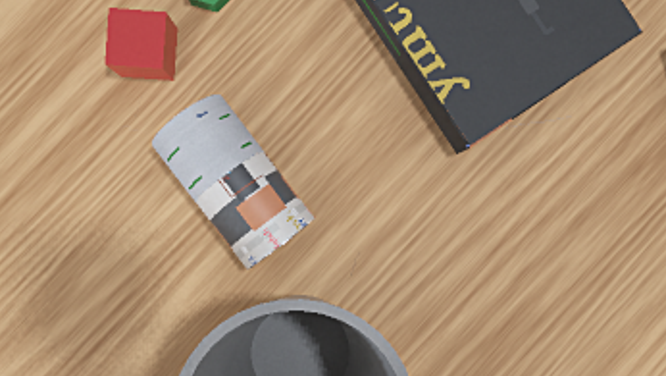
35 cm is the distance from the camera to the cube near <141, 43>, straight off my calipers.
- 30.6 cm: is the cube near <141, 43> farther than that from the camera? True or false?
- True.
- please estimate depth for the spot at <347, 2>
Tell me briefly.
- It's 38.5 cm away.
